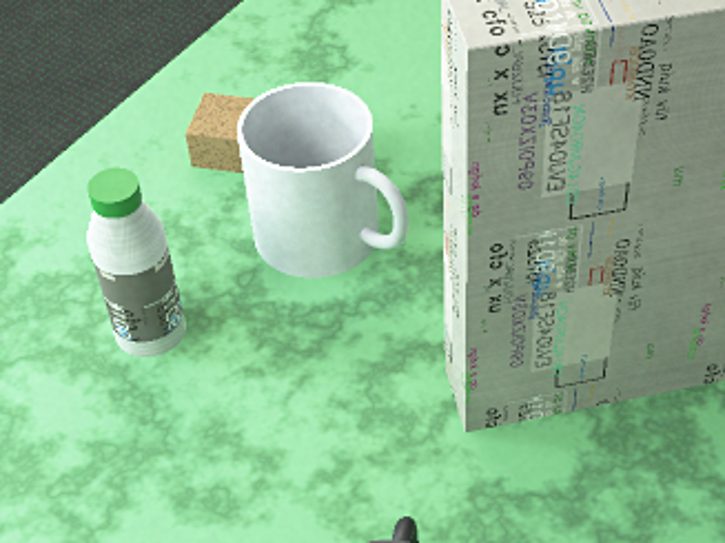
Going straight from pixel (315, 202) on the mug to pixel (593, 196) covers 23.1 cm.
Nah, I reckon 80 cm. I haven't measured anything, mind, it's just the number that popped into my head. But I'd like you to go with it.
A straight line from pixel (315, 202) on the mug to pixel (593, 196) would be 23.1 cm long.
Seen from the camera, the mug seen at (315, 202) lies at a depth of 89.5 cm.
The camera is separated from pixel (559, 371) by 82.3 cm.
